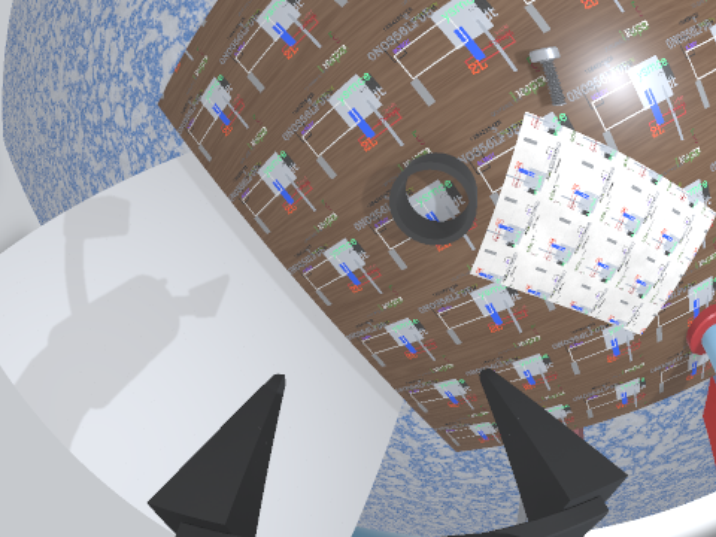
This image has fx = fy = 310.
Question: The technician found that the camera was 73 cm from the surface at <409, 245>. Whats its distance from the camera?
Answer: 73 cm

